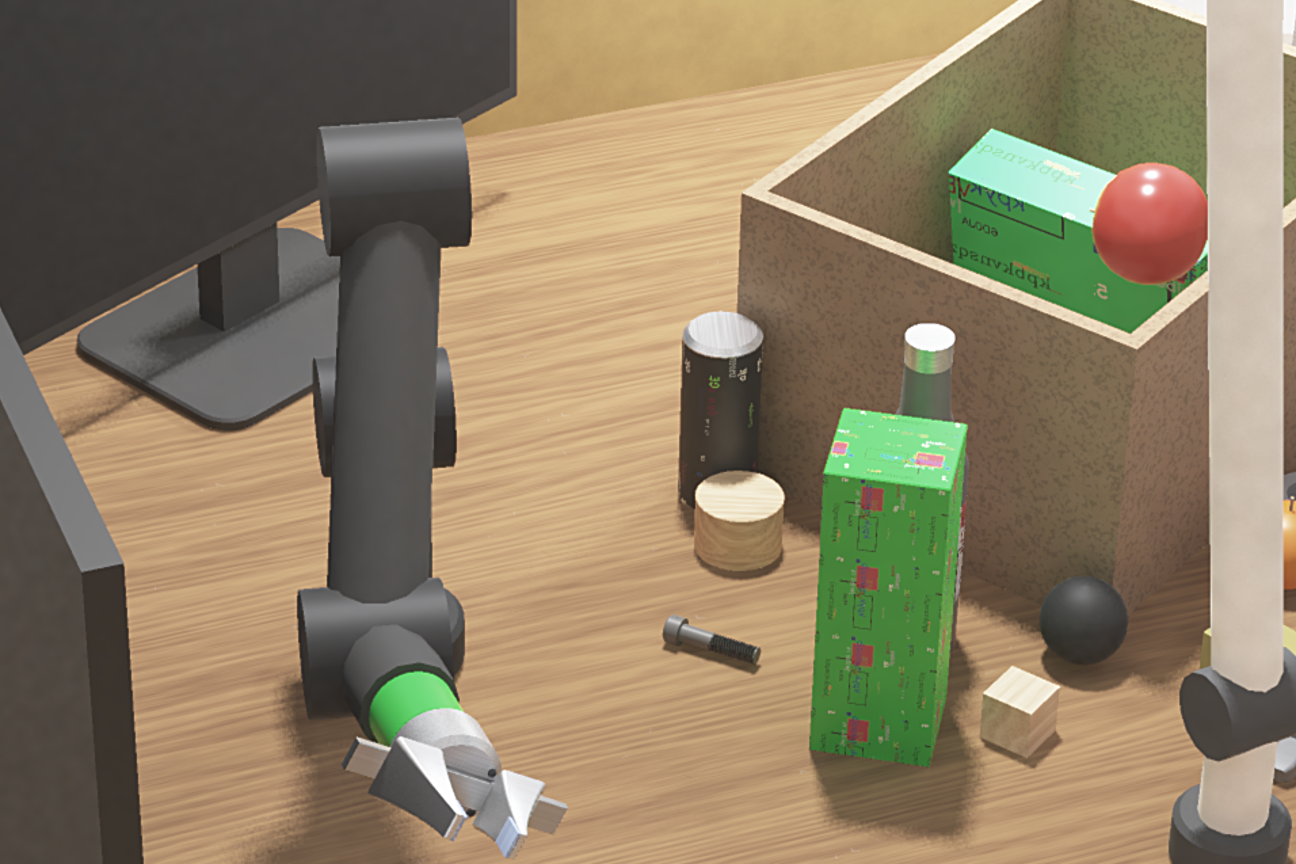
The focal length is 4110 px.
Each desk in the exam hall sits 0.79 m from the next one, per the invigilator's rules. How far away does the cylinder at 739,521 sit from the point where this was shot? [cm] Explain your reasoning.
Physical size ≈ 5.7 cm
Edges: (696, 518), (782, 522)
Size in the image = √((782 − 696)² + (522 − 518)²) = 86 px
Distance = focal length × physical size / size in the image = 4110 × 5.7 / 86 = 272.4 cm
